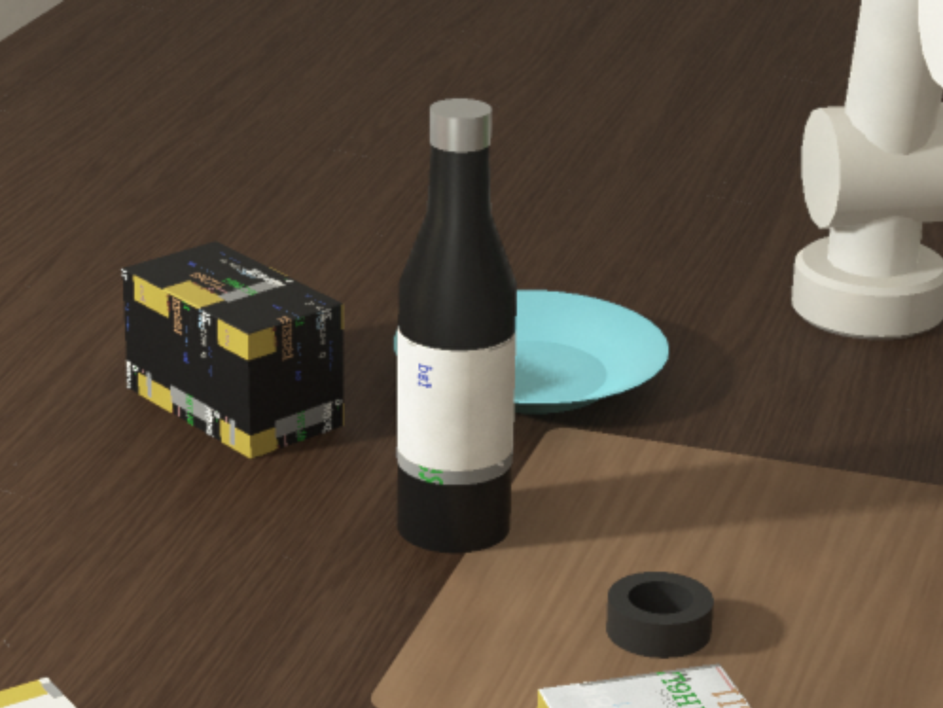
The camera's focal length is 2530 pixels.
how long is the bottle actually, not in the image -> approximately 0.24 m
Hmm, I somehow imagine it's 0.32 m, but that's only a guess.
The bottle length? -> approximately 0.24 m
